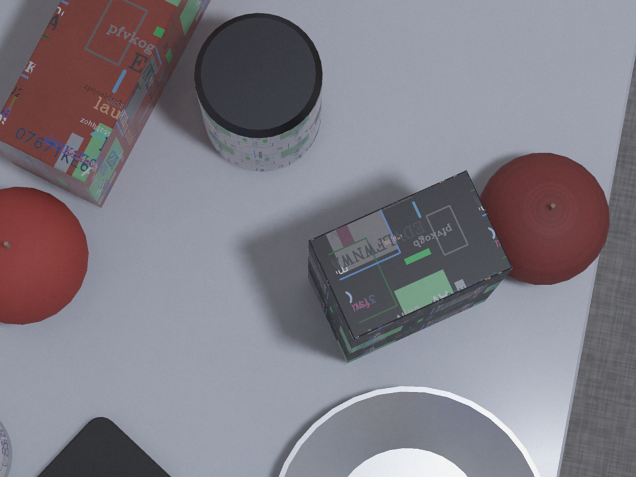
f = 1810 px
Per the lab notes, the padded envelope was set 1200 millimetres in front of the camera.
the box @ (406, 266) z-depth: 978 millimetres.
